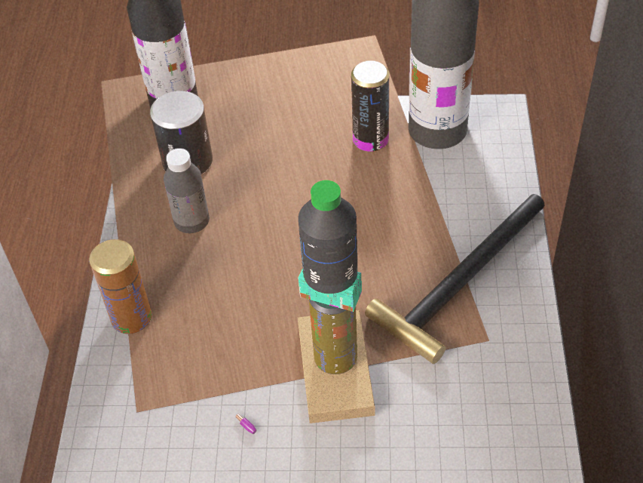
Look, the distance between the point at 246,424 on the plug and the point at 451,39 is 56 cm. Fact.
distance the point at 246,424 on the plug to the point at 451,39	56 cm
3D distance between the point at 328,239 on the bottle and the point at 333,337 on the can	18 cm
